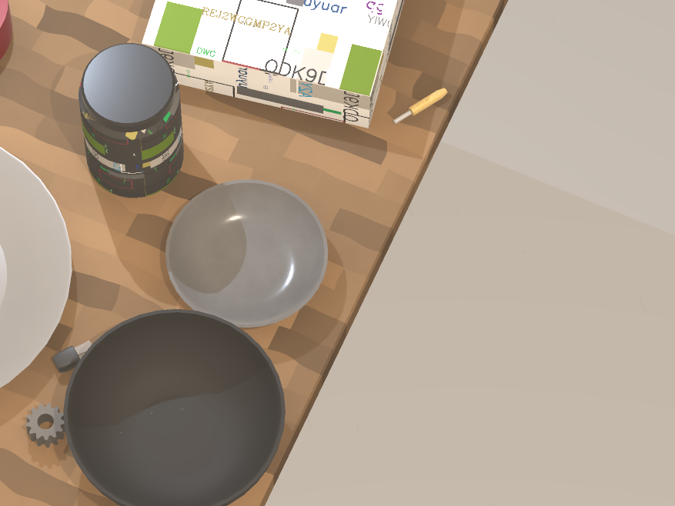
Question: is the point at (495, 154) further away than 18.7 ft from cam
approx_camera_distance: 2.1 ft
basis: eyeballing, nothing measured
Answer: No.

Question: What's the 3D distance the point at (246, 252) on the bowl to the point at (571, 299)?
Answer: Approximately 3.1 ft.

